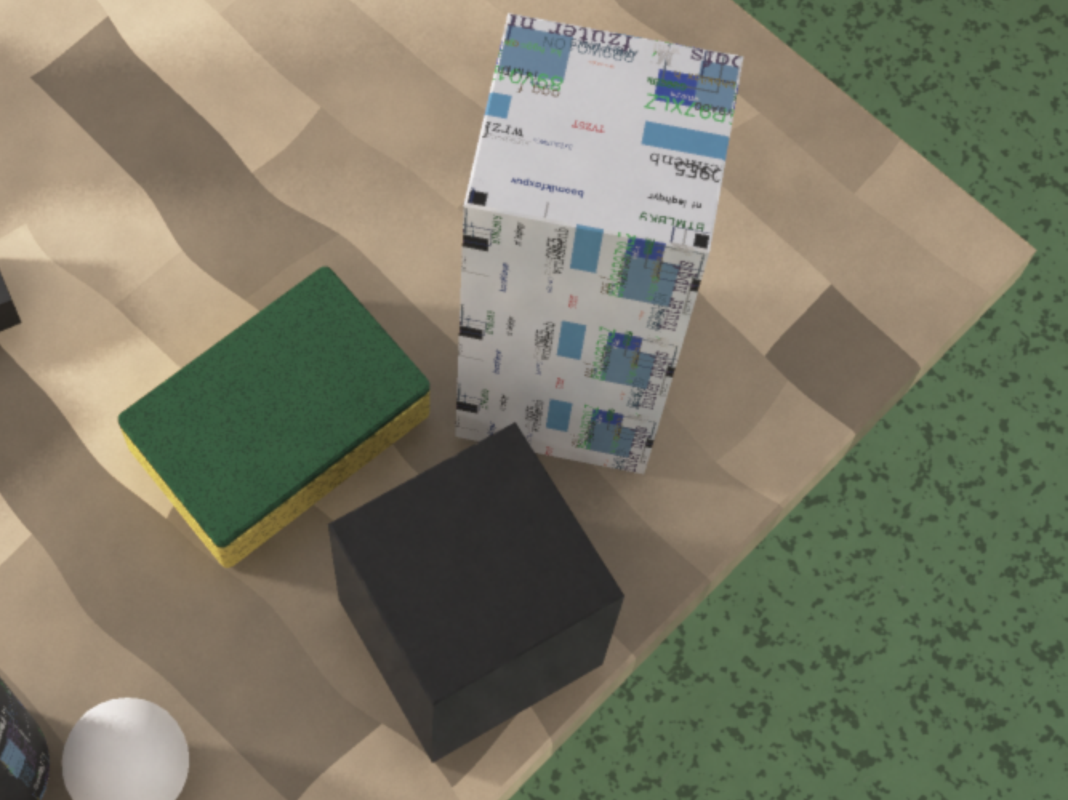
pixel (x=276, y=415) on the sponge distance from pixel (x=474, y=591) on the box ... 124 mm.
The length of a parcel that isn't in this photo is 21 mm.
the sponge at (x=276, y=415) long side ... 100 mm.
